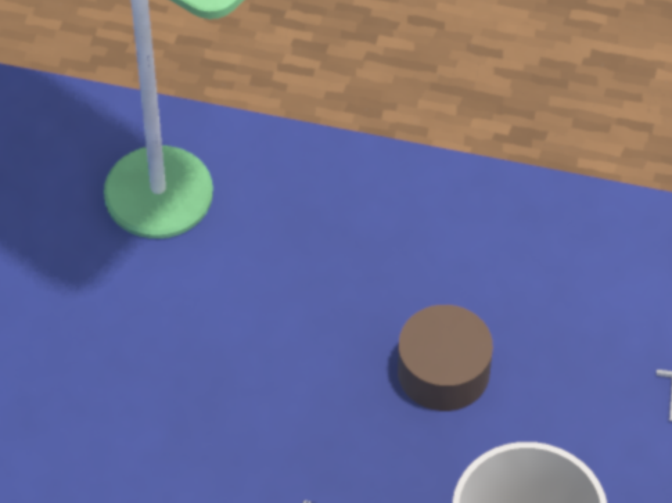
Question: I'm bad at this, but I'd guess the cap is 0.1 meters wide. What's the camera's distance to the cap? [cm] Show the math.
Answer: Actual size ≈ 5.1 cm
Endpoints: (398, 358), (491, 358)
Size in the image = 491 − 398 = 93 px
Focal length ≈ 2460 px
Distance = focal length × actual size / size in the image = 2460 × 5.1 / 93 = 134.9 cm
